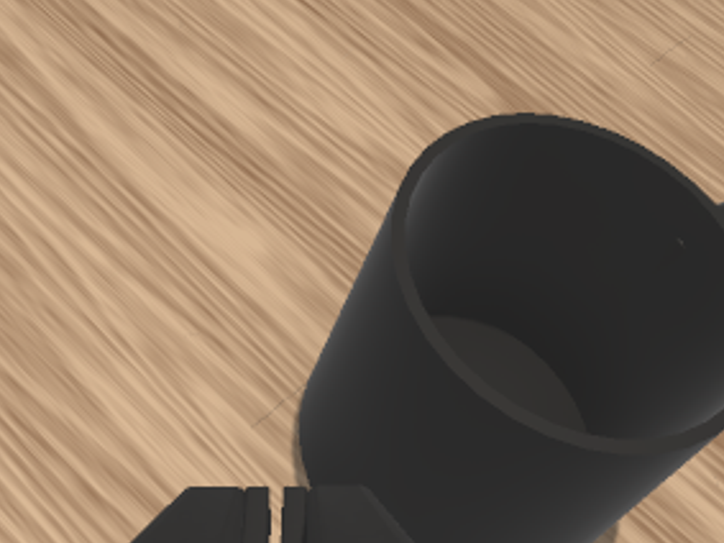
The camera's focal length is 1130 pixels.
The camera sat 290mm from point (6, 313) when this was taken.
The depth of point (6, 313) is 290mm.
